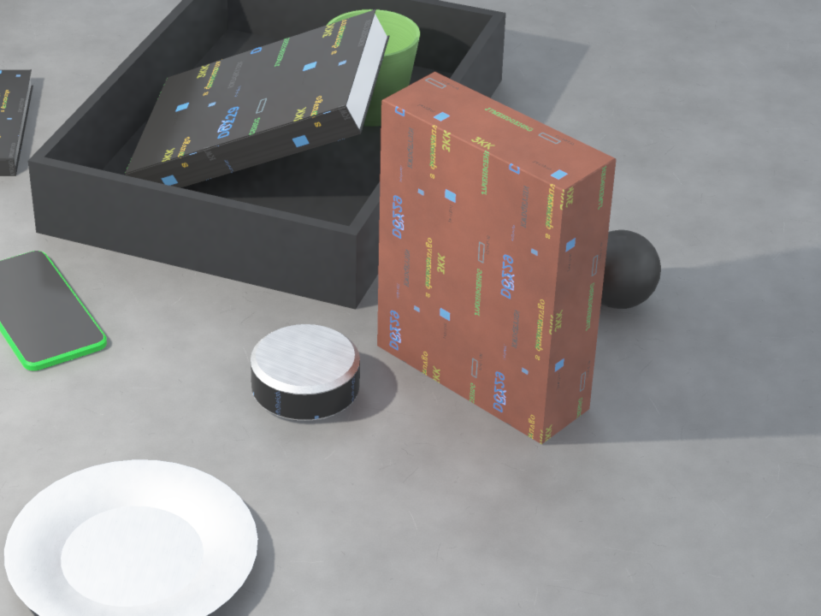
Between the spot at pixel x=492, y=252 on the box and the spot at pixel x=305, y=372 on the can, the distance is 0.18 metres.
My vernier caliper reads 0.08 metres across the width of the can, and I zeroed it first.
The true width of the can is 0.08 metres.
